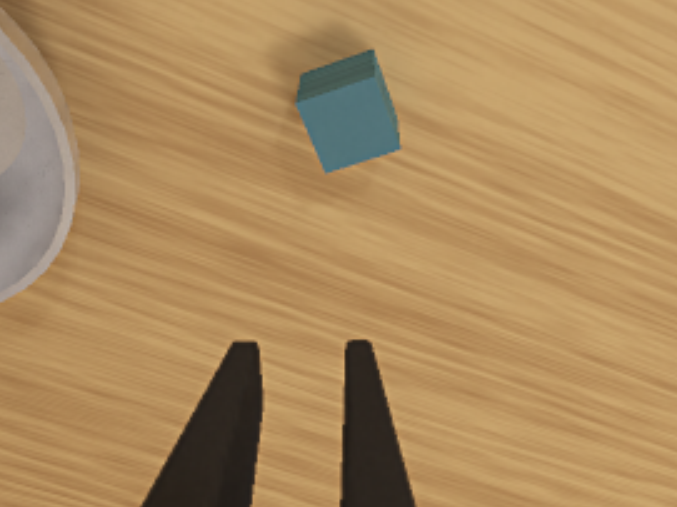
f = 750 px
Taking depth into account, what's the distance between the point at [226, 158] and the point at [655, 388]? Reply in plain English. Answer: About 200 millimetres, straight-line.
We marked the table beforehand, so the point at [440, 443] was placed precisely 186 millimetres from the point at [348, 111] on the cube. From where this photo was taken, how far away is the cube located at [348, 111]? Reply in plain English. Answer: That's 237 millimetres.
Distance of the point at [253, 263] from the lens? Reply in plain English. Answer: Depth: 302 millimetres.
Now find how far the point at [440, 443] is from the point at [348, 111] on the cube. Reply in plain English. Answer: It comes to 186 millimetres.
